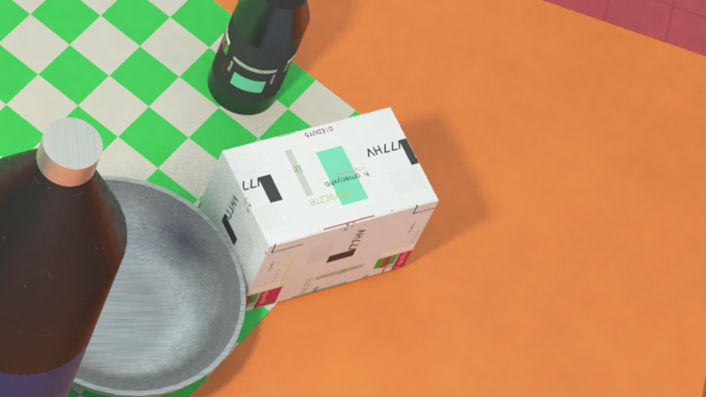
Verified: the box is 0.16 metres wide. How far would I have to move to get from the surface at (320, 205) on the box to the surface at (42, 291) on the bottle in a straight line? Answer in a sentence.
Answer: As the crow flies, the surface at (320, 205) on the box to the surface at (42, 291) on the bottle is 0.39 metres.
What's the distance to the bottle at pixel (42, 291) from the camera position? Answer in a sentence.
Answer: The bottle at pixel (42, 291) is at a depth of 2.34 metres.
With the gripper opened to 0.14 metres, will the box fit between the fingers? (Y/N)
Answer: N.
